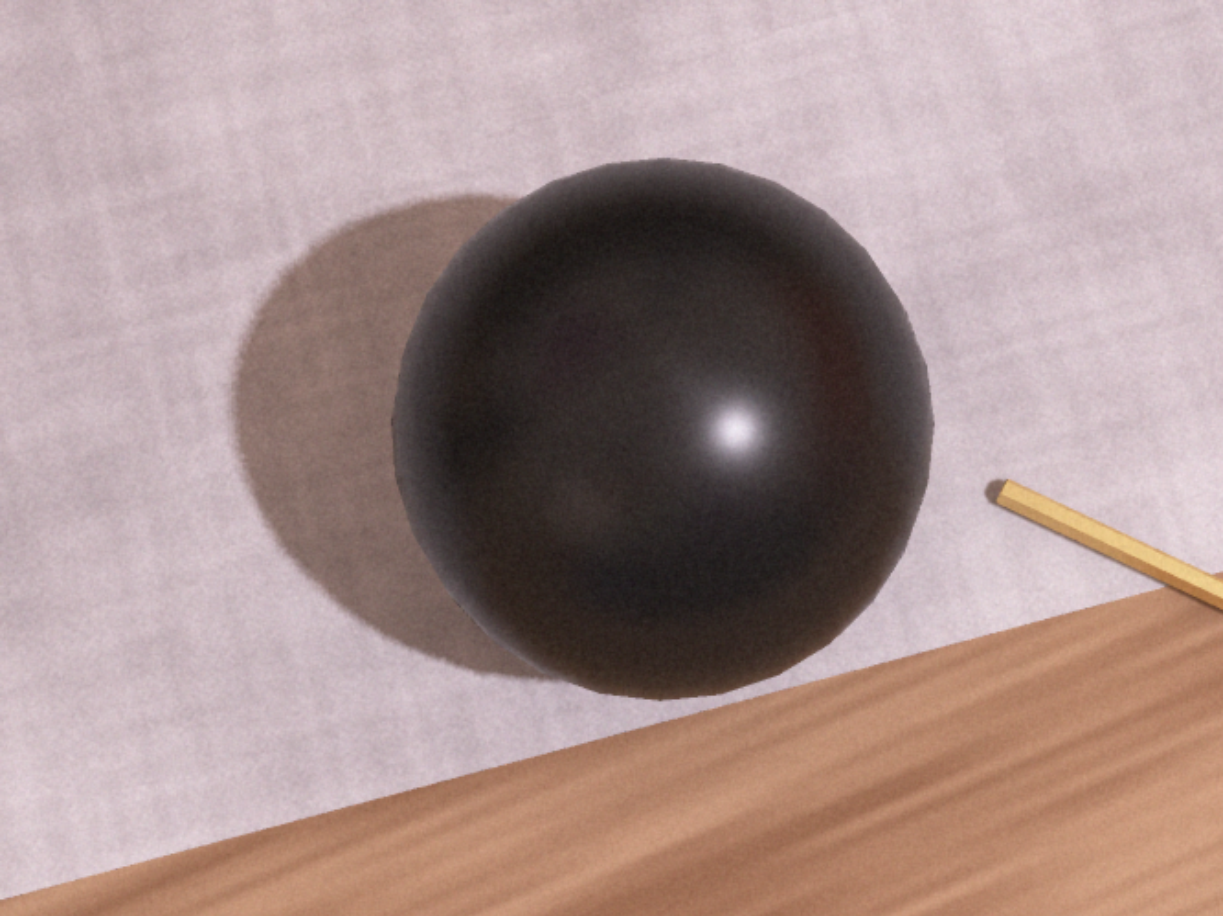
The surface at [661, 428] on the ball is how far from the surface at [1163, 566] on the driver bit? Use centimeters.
about 9 cm
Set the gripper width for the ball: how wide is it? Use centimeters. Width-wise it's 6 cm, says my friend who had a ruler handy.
6 cm
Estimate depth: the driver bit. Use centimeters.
about 28.2 cm
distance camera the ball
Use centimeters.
about 22.6 cm
